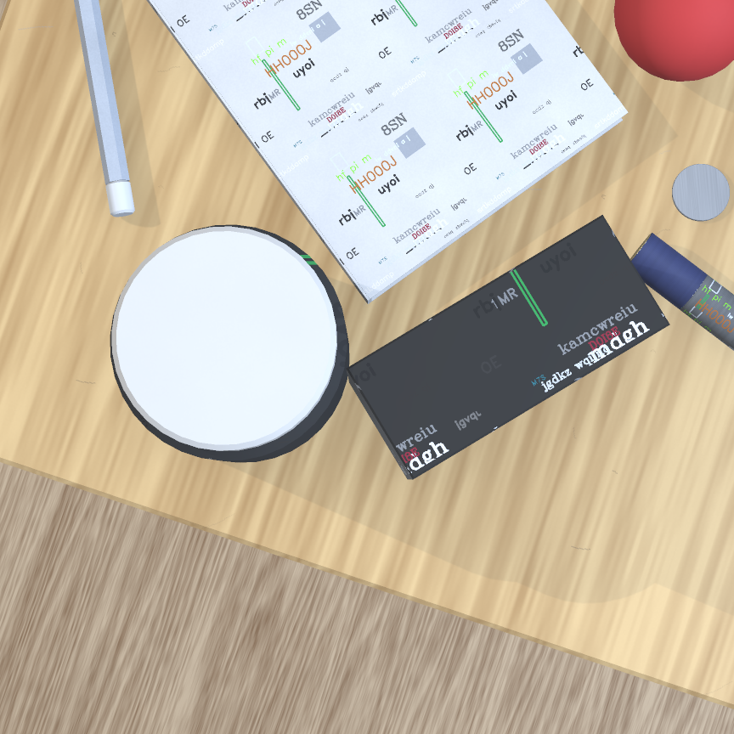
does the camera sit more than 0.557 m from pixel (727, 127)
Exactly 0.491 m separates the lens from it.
no

